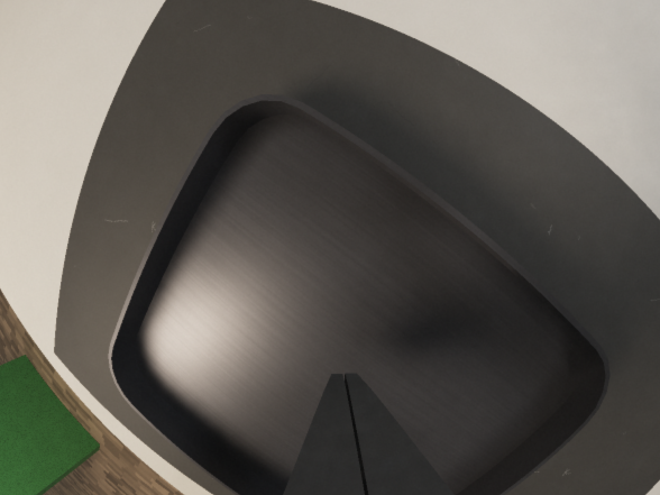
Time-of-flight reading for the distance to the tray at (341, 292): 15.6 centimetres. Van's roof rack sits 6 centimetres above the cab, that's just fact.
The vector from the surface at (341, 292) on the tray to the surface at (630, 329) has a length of 16.9 centimetres.
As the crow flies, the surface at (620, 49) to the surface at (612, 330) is 15.9 centimetres.
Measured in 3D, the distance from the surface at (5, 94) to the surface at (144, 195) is 29 centimetres.
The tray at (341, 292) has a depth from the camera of 15.6 centimetres.
